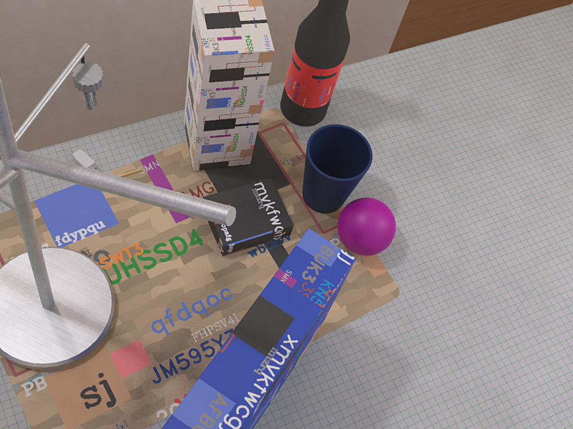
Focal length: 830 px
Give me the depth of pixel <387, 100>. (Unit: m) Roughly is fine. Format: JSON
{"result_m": 1.08}
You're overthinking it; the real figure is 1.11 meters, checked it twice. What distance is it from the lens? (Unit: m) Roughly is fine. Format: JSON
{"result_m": 1.11}
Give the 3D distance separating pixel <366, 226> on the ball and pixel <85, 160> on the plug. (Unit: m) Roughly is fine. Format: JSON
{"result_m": 0.34}
